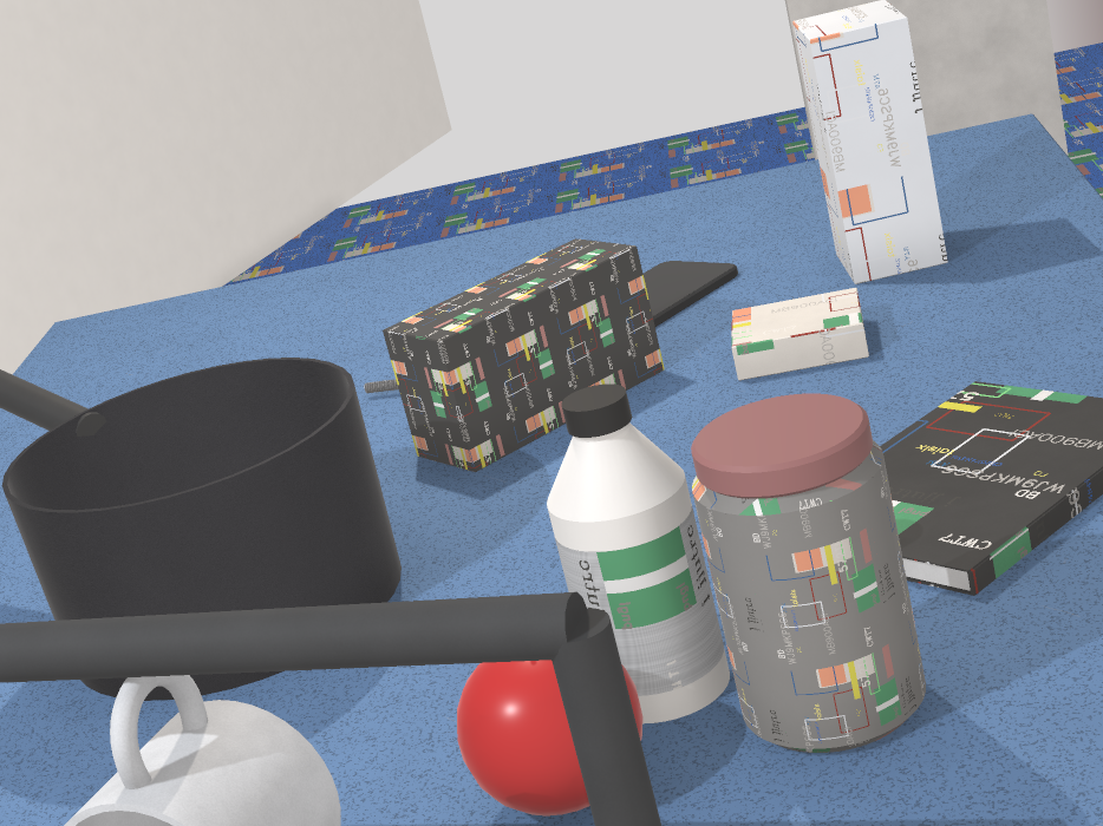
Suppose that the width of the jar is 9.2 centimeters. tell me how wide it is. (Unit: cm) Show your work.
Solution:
Physical span ≈ 9.2 cm, as given
No estimate is needed, so the answer is 9.2 cm.
